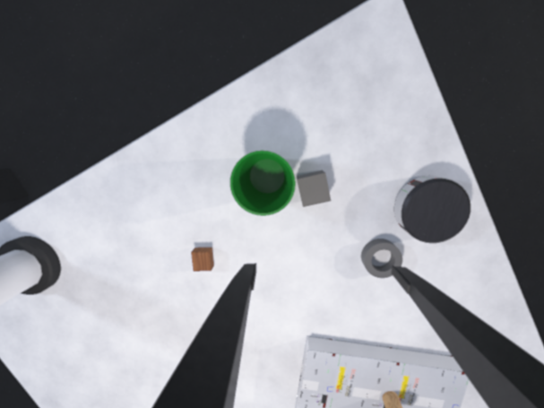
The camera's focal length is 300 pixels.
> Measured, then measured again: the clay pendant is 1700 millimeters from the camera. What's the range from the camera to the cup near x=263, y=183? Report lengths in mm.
407
